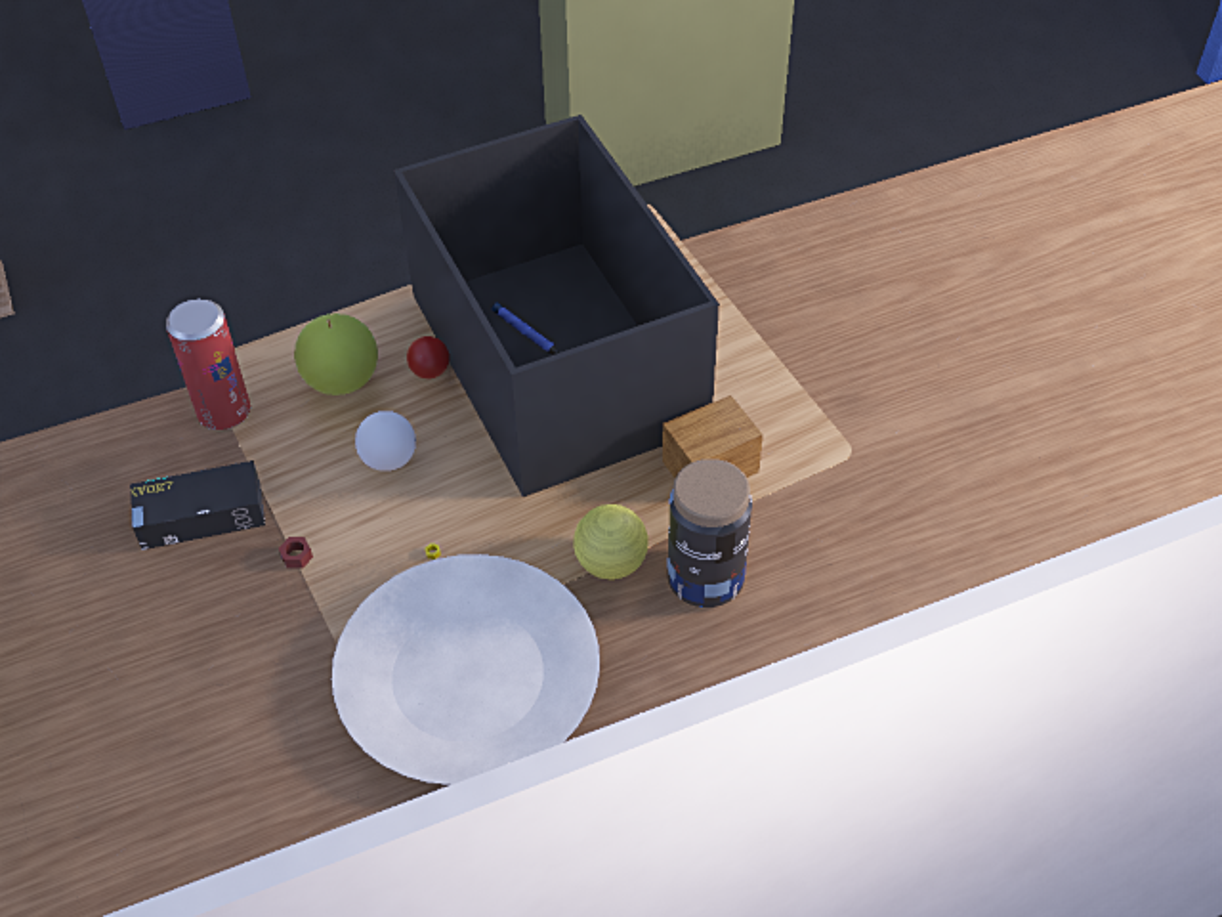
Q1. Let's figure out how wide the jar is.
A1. 0.07 m

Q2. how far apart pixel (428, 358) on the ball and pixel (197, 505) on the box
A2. 0.27 m

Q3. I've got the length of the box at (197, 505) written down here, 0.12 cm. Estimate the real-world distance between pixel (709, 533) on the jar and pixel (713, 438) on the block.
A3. 0.16 m

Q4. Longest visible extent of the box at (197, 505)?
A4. That 0.12 cm doesn't fit this picture. I'd estimate 0.12 m.

